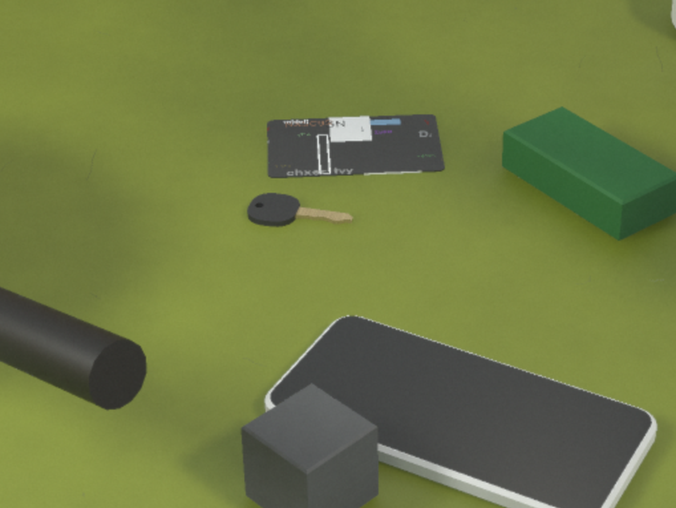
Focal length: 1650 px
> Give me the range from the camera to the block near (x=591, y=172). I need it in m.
0.754 m
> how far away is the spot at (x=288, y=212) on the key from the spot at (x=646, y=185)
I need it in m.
0.165 m
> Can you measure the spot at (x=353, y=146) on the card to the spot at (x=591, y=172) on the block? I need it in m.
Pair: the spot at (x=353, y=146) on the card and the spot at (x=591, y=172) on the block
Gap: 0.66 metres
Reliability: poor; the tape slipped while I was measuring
0.127 m
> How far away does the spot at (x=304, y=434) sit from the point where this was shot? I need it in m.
0.593 m
